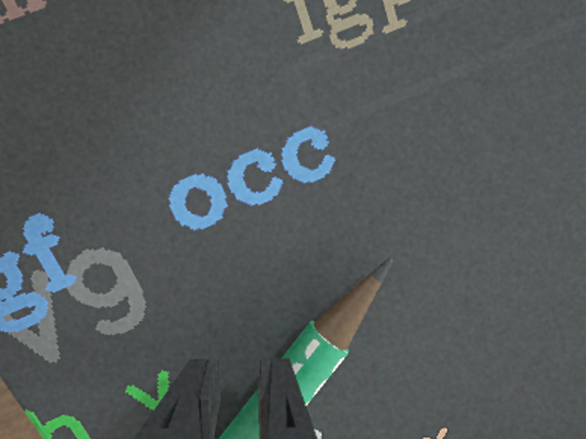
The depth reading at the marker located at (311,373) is 11.8 cm.
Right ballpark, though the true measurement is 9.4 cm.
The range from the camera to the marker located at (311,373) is 9.4 cm.
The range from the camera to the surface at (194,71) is 8.3 cm.
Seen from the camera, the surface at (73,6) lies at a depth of 7.6 cm.
